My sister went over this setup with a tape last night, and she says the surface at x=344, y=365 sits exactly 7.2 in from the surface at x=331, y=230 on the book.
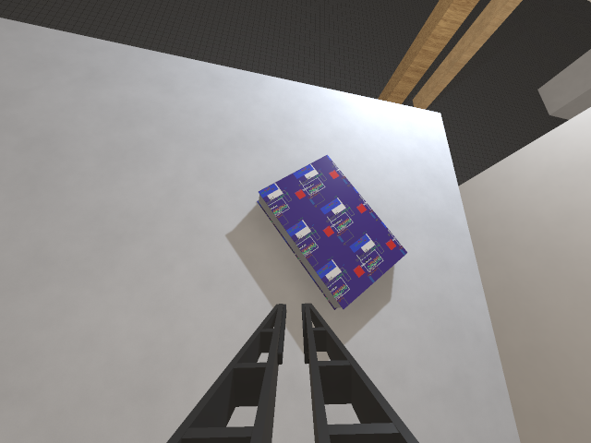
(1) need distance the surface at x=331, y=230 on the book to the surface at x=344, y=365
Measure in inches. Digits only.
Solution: 7.2
